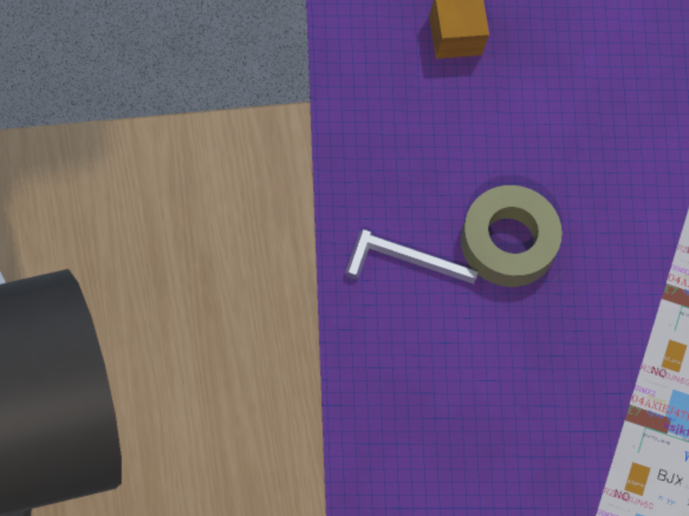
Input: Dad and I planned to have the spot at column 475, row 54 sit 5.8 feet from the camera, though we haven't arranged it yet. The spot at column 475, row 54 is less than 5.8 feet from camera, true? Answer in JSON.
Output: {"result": false}
